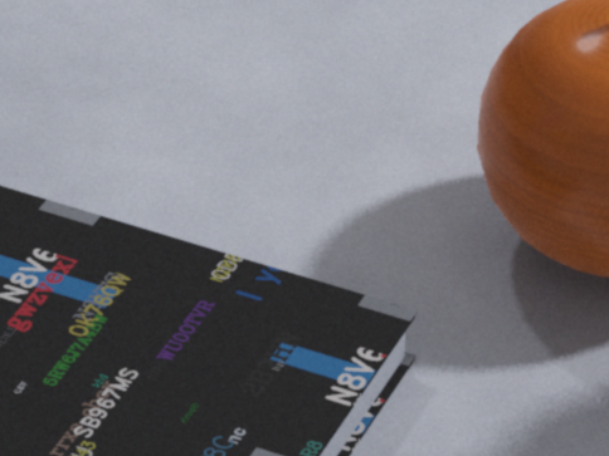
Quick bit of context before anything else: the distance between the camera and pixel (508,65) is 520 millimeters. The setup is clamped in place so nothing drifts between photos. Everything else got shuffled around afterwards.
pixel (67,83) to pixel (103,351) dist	84 millimeters
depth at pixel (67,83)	575 millimeters
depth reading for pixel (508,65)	520 millimeters
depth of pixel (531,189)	514 millimeters
